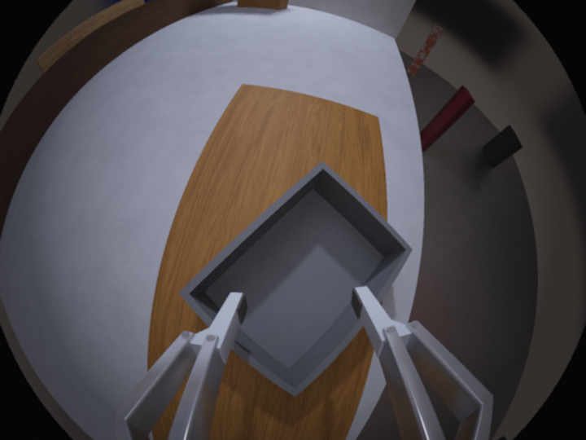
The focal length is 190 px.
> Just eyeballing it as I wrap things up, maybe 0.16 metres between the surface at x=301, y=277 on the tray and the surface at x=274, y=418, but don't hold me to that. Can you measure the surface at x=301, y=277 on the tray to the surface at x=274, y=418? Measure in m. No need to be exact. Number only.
0.18
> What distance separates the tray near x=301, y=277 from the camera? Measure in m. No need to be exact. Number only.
0.2
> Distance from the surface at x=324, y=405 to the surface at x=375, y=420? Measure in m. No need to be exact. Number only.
1.15
